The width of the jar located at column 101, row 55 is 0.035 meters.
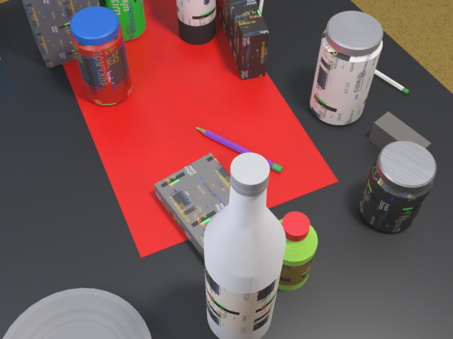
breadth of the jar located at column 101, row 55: 0.035 meters
